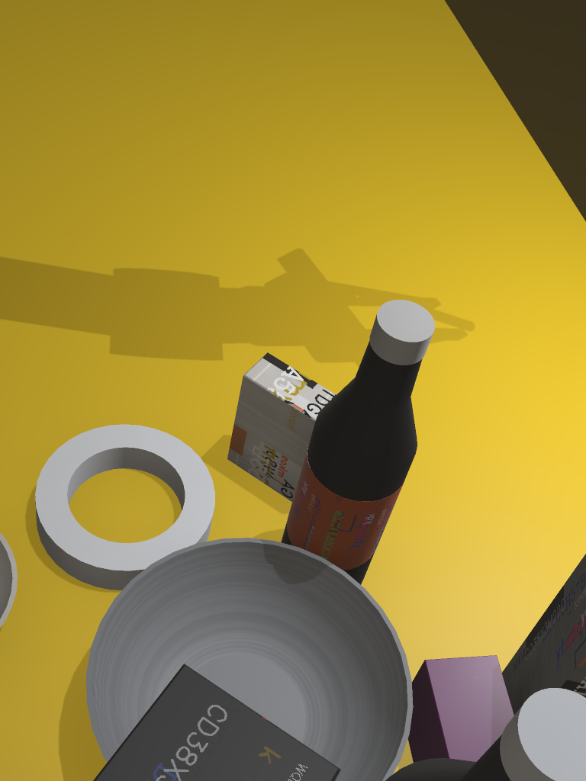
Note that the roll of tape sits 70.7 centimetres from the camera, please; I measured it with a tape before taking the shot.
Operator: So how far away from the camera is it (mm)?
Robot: The roll of tape sits 707 millimeters from the camera.
